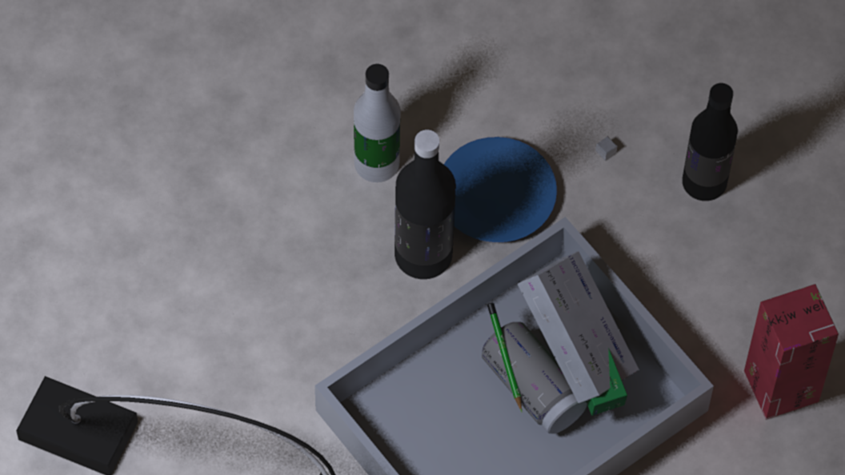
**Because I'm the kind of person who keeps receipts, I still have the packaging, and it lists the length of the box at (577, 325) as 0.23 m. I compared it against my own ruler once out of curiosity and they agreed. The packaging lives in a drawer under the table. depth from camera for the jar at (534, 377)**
Roughly 5.6 m

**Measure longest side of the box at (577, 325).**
0.23 m

